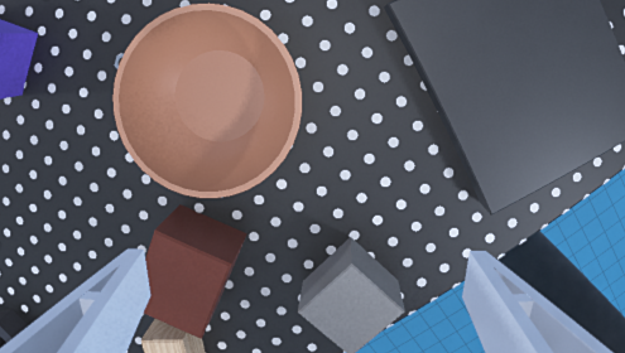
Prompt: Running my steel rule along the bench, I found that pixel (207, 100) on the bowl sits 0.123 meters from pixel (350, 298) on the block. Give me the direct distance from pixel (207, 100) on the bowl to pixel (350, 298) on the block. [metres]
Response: 0.123 meters

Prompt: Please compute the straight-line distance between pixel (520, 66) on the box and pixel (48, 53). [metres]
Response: 0.252 meters

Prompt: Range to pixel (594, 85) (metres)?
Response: 0.227 meters

